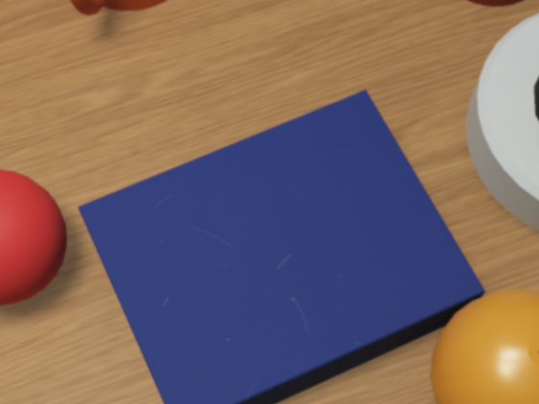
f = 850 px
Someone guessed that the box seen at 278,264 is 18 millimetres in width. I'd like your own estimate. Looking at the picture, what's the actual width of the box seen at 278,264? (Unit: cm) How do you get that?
Depth ~ 41.8 cm
Edge pixels: (130, 326), (427, 194)
Apparent size = sqrt((427 - 130)**2 + (326 - 194)**2) = 325 px
True size = depth * apparent size / focal length = 41.8 * 325 / 850 = 16.0 cm
